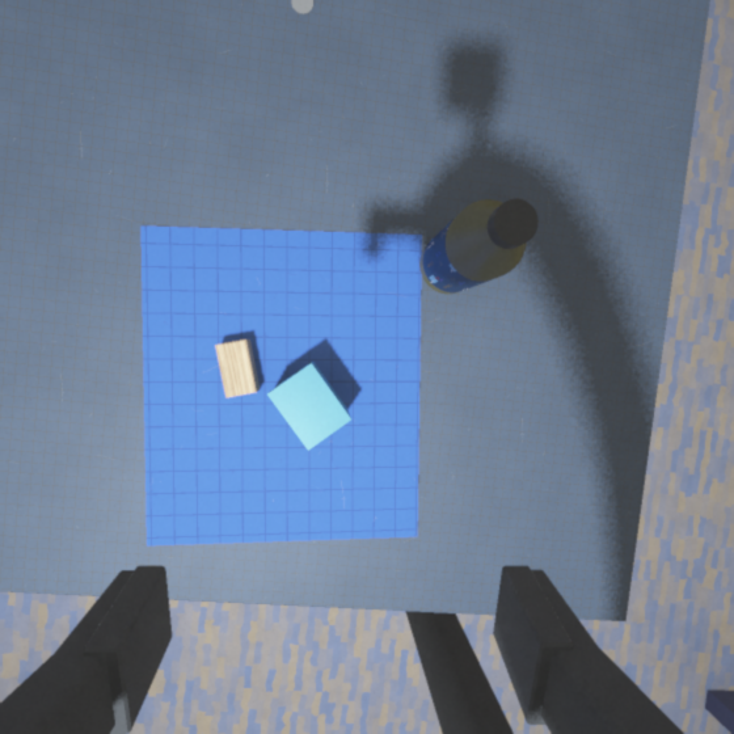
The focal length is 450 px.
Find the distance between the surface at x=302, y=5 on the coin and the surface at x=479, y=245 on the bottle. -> approximately 313 millimeters
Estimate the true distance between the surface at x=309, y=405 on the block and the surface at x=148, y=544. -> approximately 222 millimeters
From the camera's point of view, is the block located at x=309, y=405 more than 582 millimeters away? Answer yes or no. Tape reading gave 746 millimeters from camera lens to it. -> yes
